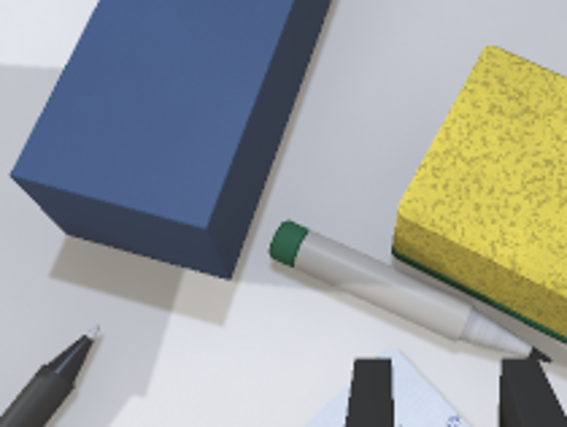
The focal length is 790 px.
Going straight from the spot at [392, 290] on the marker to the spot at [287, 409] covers 4.5 centimetres.
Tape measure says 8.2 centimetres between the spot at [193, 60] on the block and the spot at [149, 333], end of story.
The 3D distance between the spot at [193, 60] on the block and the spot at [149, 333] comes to 8.2 centimetres.
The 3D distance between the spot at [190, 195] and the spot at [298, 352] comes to 6.2 centimetres.
